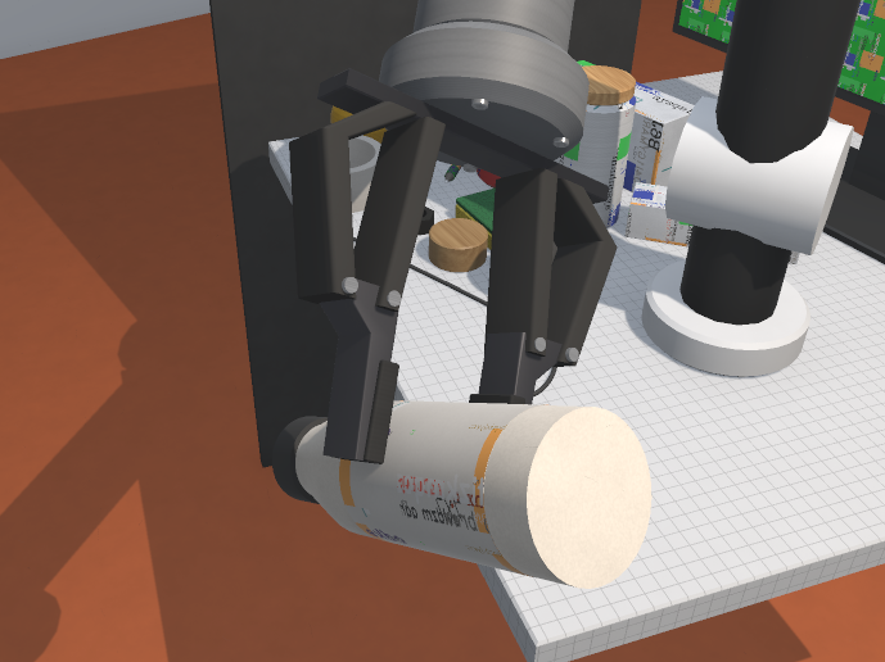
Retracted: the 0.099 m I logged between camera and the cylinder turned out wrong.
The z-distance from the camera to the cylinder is 0.892 m.
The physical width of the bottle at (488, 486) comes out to 0.041 m.
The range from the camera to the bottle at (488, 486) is 0.23 m.
